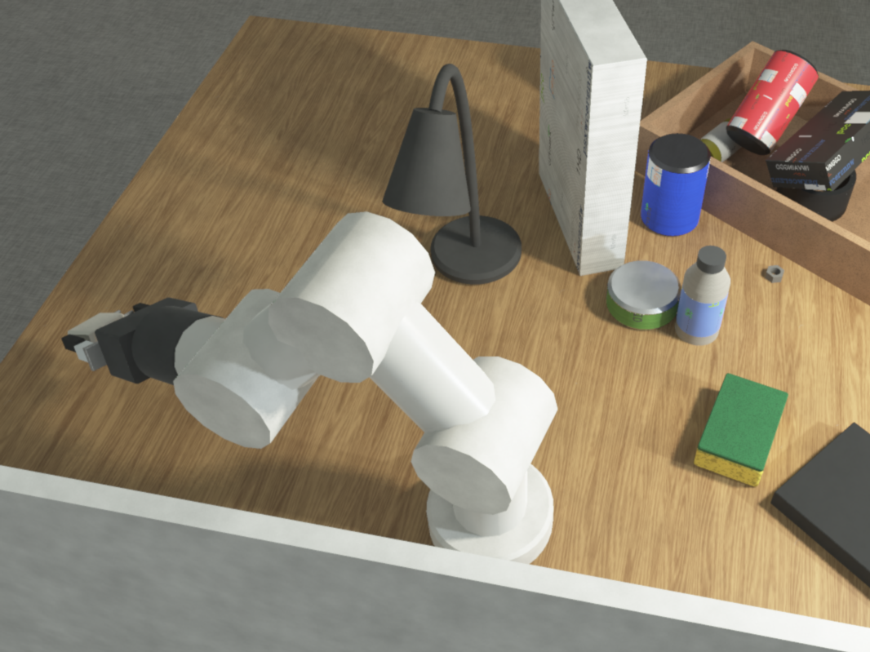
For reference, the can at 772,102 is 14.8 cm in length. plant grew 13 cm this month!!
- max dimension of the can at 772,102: 14.8 cm.
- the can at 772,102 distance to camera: 135.4 cm.
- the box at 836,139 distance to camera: 128.4 cm.
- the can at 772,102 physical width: 7.3 cm.
